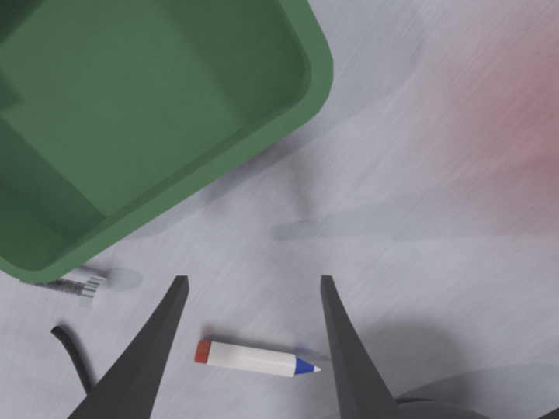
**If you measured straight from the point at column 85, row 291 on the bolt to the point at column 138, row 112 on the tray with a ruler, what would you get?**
Roughly 11 cm in a straight line.

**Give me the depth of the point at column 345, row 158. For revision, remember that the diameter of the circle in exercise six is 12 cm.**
About 15.4 cm from the camera.

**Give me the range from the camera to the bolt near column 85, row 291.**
Close to 17.4 cm.

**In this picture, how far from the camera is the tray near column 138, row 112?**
Estimated at 13.9 cm.

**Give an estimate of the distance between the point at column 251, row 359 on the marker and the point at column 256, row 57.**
19 cm or so.

